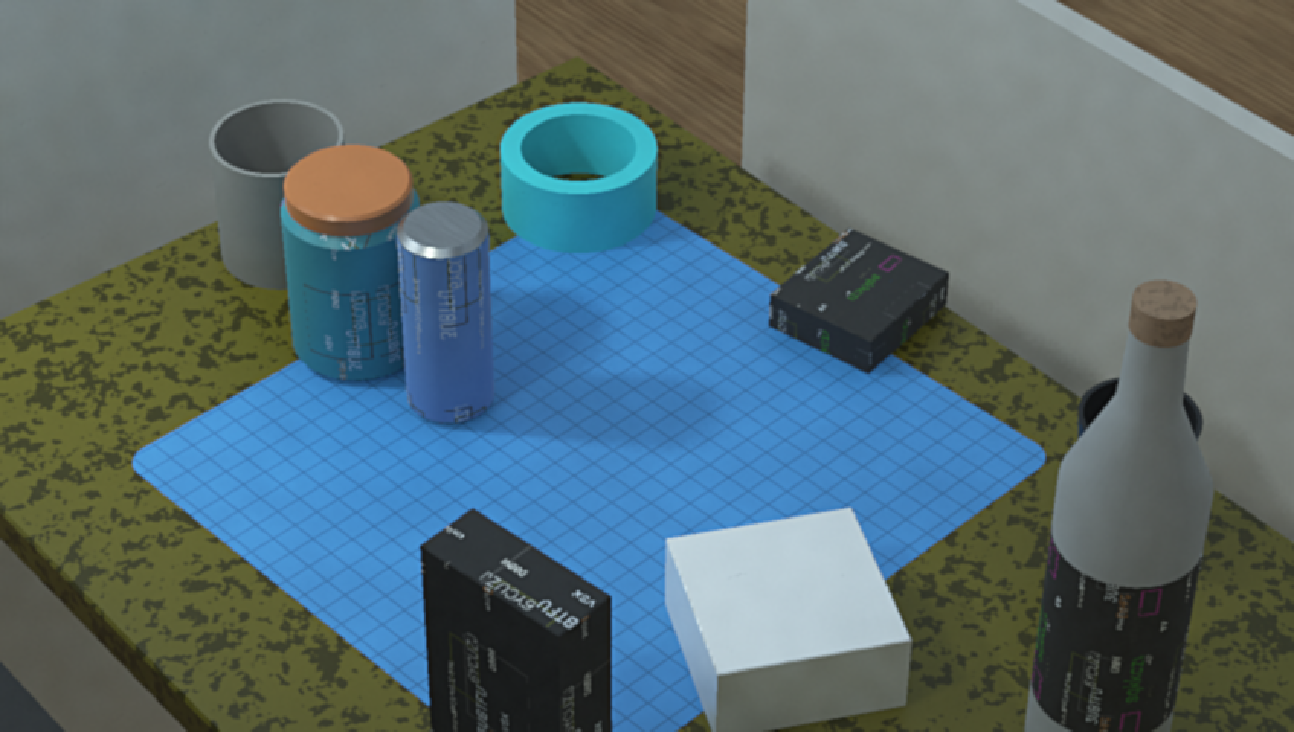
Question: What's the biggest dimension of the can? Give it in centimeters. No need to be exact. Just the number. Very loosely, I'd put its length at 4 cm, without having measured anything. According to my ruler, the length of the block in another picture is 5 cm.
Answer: 14

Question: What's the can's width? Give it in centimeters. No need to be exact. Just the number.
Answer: 5

